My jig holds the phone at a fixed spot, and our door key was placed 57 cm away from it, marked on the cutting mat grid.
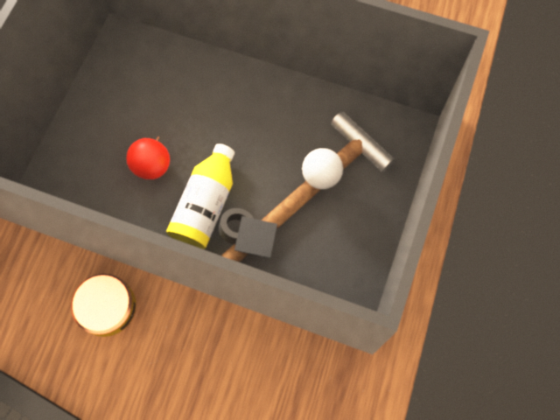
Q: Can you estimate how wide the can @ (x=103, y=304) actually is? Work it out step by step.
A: Distance from the camera ≈ 89.3 cm
Endpoints: (81, 327), (125, 283)
Size in the image = √((125 - 81)² + (327 - 283)²) = 62 px
Focal length ≈ 640 px
Physical size = distance from the camera · size in the image / focal length = 89.3 · 62 / 640 = 8.7 cm
